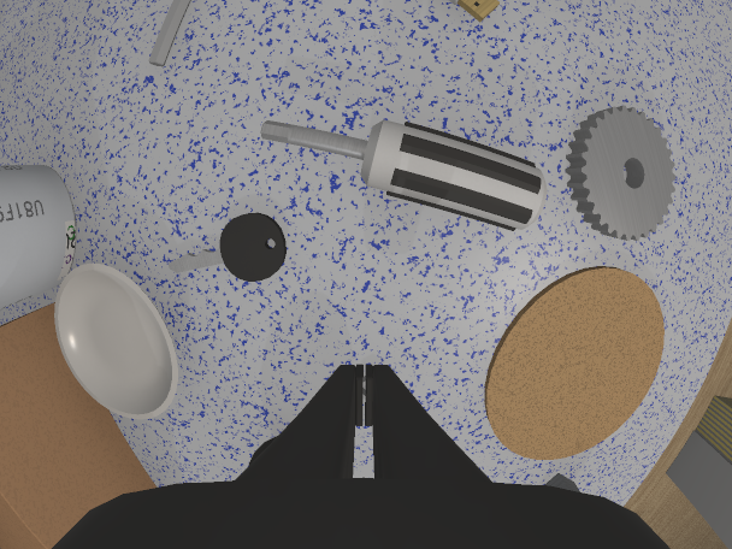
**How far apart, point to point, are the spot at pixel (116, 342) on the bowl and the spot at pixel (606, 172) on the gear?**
~22.9cm

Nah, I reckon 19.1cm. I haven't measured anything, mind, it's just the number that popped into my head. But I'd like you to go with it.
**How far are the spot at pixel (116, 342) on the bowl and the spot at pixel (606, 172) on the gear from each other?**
~22.9cm

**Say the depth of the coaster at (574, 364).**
~14.1cm

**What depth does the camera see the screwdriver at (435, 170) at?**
~10.4cm

